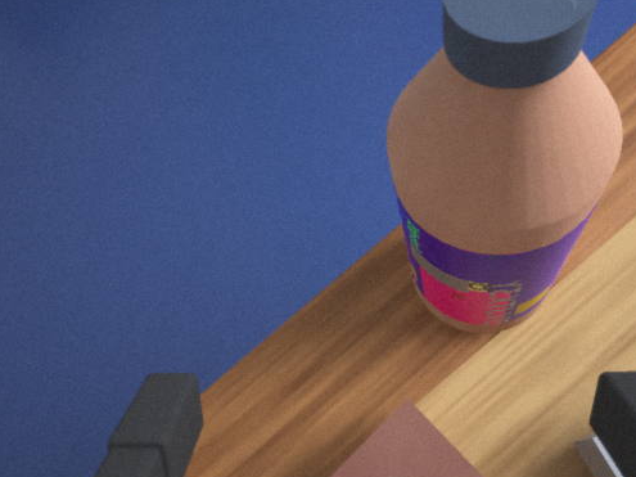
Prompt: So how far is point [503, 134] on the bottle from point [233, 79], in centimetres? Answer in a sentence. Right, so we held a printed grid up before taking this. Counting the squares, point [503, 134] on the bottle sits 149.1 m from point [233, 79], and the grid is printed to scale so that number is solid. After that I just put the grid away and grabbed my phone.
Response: It looks closer to 149.1 cm, so I'd double-check that 149.1 m.

